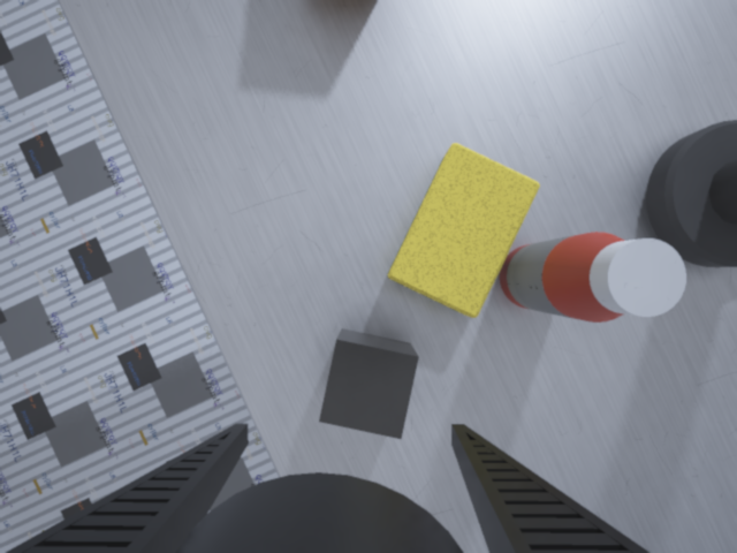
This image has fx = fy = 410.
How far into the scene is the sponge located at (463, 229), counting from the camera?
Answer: Estimated at 24.2 cm.
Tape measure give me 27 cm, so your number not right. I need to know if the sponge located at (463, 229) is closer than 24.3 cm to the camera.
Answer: nope
